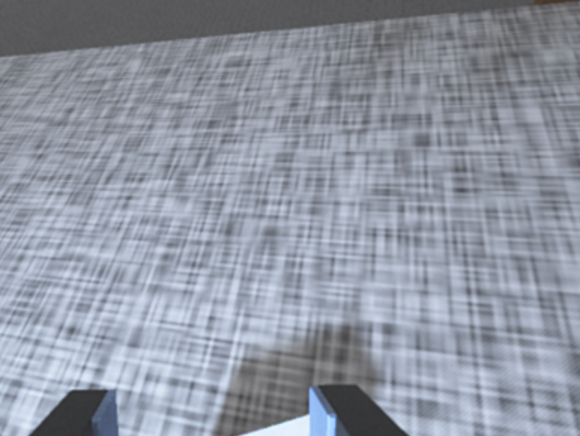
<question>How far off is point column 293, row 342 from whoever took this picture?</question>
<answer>26 cm</answer>
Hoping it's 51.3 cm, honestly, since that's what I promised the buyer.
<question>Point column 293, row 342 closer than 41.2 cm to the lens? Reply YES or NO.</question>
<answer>YES</answer>
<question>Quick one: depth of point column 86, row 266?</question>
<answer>30.6 cm</answer>
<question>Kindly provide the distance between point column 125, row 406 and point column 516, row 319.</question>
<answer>24.6 cm</answer>
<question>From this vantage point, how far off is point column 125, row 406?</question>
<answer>22.8 cm</answer>
